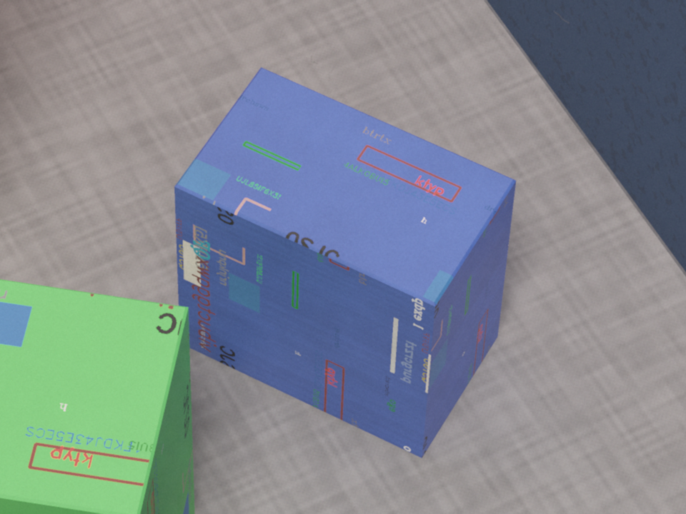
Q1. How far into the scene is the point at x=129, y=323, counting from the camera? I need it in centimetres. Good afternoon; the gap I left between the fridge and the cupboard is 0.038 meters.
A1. Along the camera's viewing axis, the point at x=129, y=323 is 87.8 centimetres out.

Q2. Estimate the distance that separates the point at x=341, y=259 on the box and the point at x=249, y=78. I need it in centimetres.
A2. Going straight from the point at x=341, y=259 on the box to the point at x=249, y=78 covers 17 centimetres.

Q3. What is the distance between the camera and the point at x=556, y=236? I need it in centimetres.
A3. The z-distance from the camera to the point at x=556, y=236 is 104.9 centimetres.

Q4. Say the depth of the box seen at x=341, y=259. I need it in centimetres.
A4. Seen from the camera, the box seen at x=341, y=259 lies at a depth of 93.2 centimetres.

